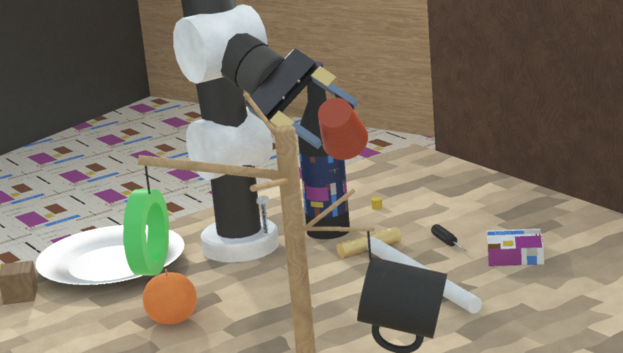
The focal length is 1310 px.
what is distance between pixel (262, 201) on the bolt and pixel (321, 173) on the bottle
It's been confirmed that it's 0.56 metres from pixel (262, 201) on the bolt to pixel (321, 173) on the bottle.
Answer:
0.56 metres
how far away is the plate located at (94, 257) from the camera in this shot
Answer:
1.73 metres
